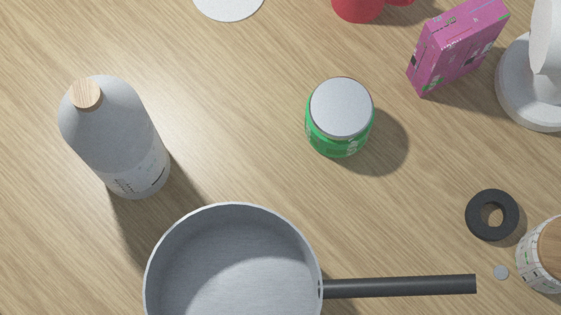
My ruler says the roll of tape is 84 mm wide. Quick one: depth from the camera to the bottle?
around 1250 mm
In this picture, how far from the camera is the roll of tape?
around 1539 mm
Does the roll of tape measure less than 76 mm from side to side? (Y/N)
N
